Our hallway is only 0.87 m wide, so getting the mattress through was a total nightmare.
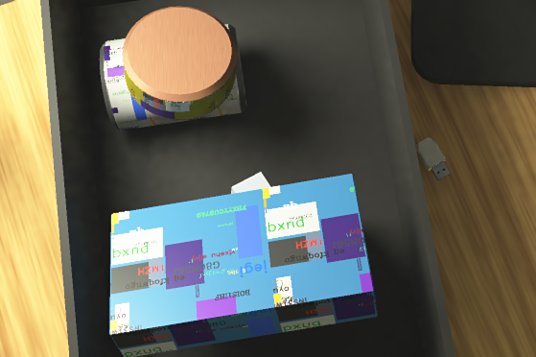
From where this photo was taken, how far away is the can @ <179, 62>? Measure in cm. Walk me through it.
Real size ≈ 8.2 cm
Endpoints: (123, 63), (235, 63)
Apparent size = 235 − 123 = 112 px
Focal length ≈ 960 px
Distance = focal length × real size ÷ apparent size = 960 × 8.2 ÷ 112 = 70.3 cm
